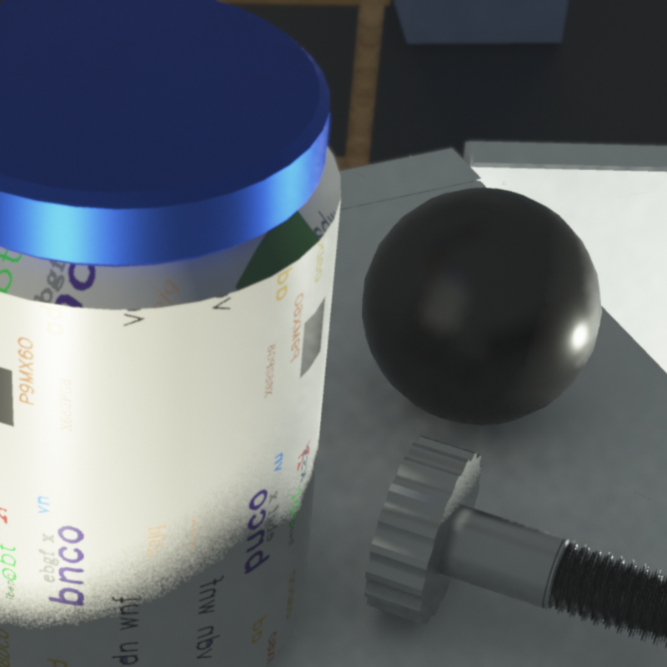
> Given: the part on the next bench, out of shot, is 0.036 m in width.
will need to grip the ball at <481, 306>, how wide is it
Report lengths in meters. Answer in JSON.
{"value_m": 0.055}
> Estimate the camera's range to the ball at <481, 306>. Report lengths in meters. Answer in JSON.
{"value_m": 0.435}
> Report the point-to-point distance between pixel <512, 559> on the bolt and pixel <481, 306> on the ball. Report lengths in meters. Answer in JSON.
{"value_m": 0.064}
